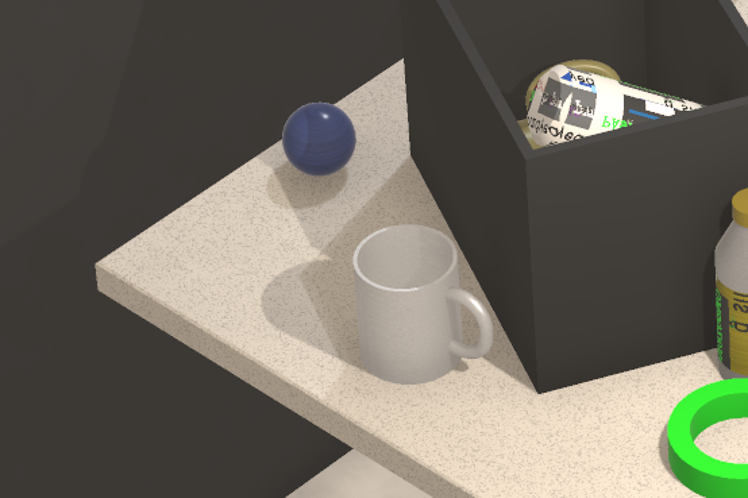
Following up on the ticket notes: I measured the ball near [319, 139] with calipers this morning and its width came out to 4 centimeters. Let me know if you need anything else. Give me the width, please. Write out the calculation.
True size ~ 4.0 cm (given)
There's nothing to calculate: the width is 4.0 cm.
